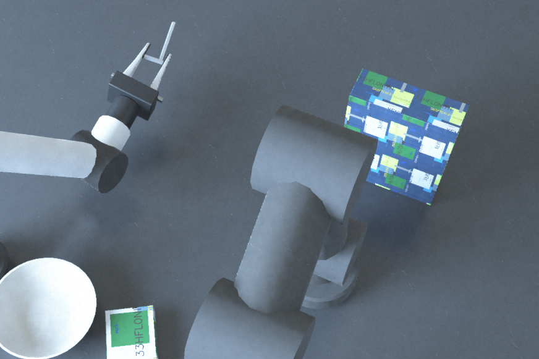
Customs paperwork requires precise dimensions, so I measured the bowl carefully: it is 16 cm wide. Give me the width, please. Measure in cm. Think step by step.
True size = 16.0 cm (given)
There's nothing to calculate: the width is 16.0 cm.
